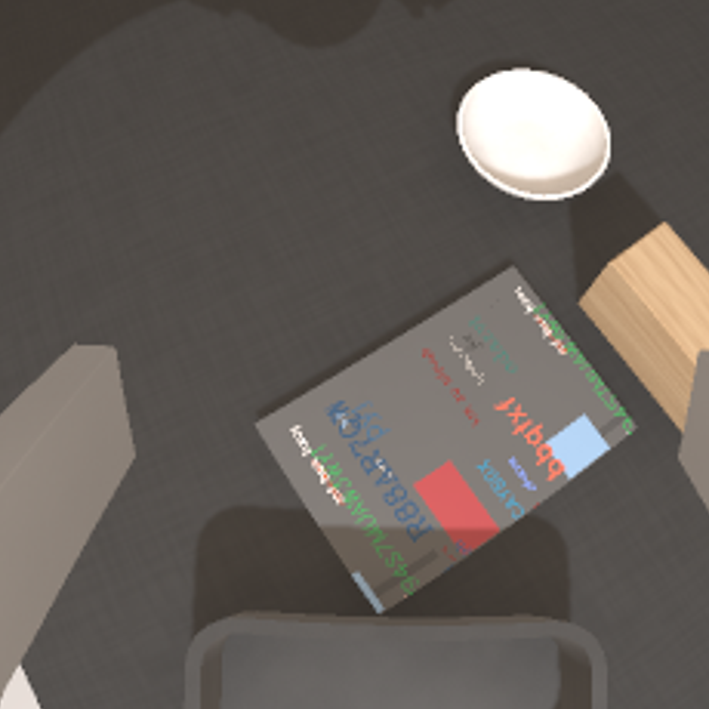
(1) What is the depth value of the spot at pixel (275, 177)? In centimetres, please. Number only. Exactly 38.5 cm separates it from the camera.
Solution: 38.5
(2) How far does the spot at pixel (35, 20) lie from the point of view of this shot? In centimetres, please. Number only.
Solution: 42.3
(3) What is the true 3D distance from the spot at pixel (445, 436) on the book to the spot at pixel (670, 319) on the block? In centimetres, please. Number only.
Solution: 11.8
